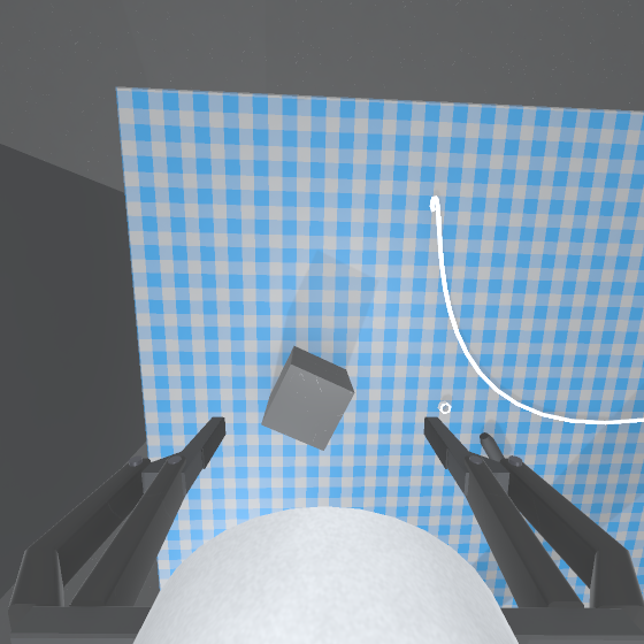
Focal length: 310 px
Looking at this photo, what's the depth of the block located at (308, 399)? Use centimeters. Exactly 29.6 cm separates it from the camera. 29.6 cm
